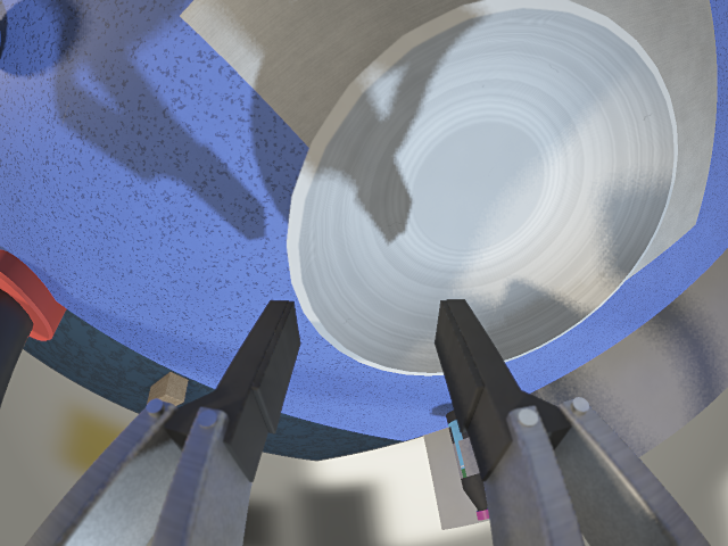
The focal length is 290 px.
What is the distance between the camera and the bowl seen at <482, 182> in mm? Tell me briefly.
I'd say 112 millimetres.
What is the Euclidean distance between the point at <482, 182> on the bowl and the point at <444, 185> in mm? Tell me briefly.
I'd say 18 millimetres.
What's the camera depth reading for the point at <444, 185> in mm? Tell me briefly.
That's 112 millimetres.
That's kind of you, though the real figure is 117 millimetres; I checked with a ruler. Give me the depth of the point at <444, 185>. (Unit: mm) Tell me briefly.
That's 117 millimetres.
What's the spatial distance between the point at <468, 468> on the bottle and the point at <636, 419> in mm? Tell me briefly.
359 millimetres
